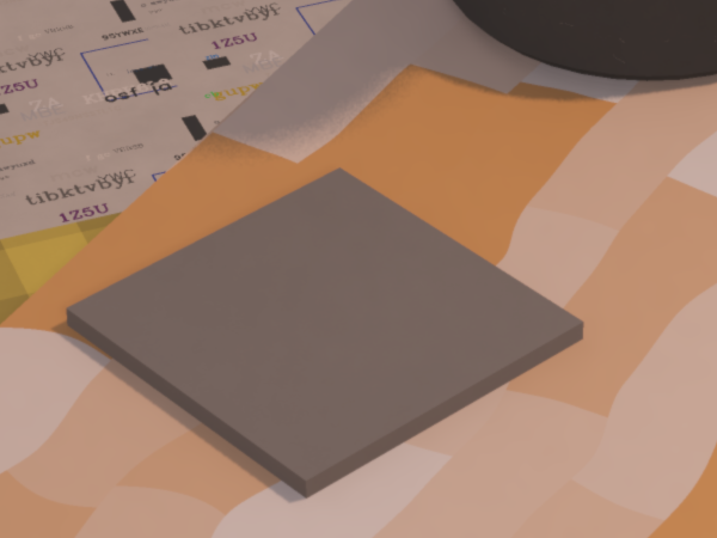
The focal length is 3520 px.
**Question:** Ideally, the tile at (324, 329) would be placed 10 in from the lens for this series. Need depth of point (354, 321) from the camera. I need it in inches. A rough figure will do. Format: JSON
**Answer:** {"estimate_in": 31}

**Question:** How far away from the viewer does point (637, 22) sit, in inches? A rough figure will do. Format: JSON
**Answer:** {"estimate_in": 34}

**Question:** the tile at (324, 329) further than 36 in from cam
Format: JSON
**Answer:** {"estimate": false}

